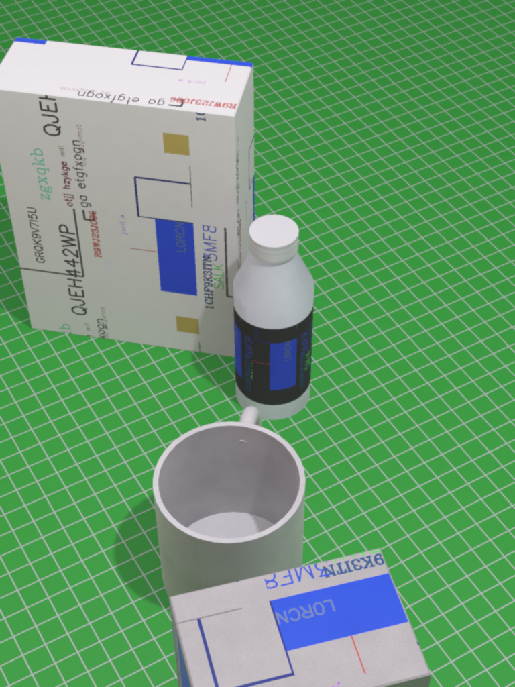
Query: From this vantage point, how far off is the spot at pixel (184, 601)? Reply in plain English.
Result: Somewhere near 54.9 centimeters.
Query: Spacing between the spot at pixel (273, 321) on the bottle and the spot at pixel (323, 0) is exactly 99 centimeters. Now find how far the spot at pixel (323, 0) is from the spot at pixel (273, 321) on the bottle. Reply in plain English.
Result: According to the information above, 99 centimeters.
